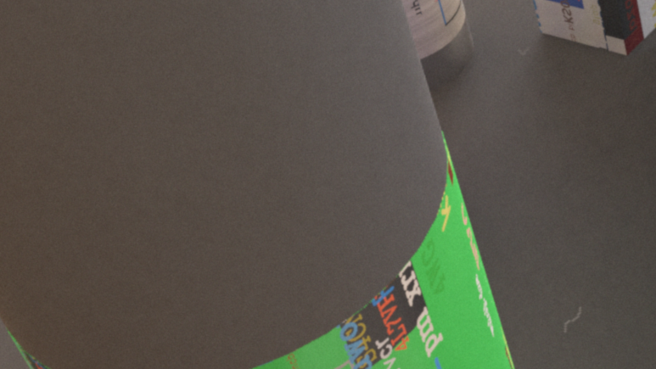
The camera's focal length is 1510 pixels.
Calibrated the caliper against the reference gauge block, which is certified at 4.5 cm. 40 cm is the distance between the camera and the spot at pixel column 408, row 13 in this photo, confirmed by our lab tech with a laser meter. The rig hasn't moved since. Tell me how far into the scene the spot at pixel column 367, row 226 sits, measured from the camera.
18.4 cm.
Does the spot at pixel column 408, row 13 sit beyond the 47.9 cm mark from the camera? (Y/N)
N.
